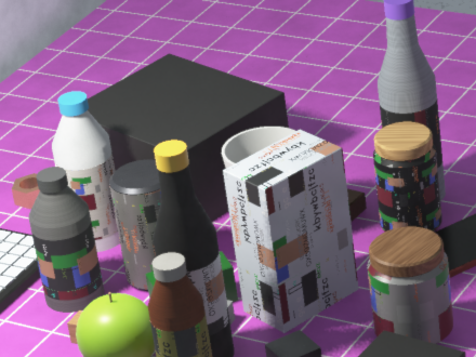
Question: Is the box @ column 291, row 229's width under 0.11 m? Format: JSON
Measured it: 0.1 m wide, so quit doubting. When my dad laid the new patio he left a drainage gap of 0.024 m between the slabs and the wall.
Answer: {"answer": true}

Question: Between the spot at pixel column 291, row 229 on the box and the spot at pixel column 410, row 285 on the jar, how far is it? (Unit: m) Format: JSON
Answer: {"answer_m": 0.12}

